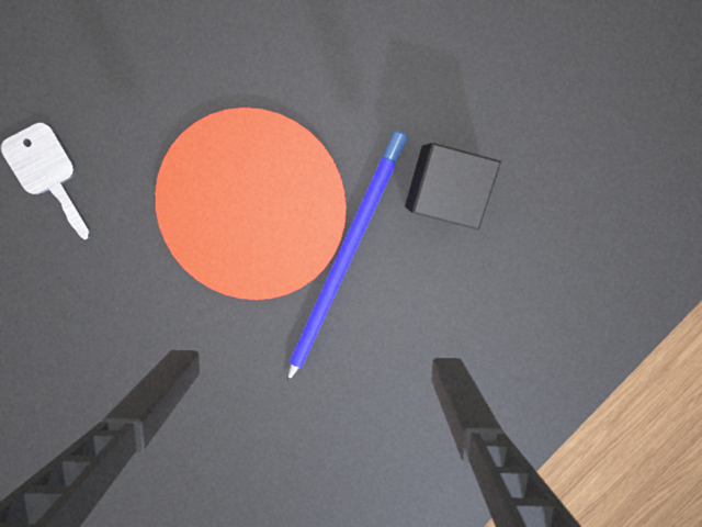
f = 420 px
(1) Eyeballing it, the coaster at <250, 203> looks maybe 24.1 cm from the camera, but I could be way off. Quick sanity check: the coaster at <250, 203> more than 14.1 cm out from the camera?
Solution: yes
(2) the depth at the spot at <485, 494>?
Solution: about 9.8 cm
